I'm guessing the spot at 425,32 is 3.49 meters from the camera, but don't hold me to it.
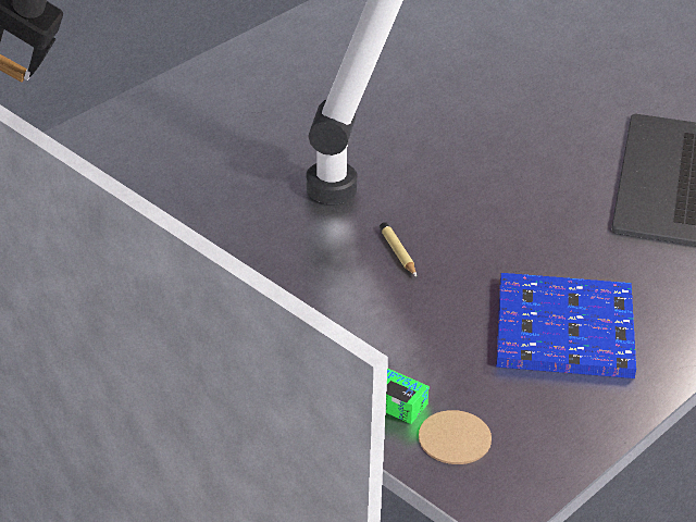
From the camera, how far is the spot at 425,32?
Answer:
2.99 meters
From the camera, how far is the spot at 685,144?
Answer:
2.7 meters
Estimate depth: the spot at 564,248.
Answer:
2.48 meters
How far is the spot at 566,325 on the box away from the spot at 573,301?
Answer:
0.06 meters
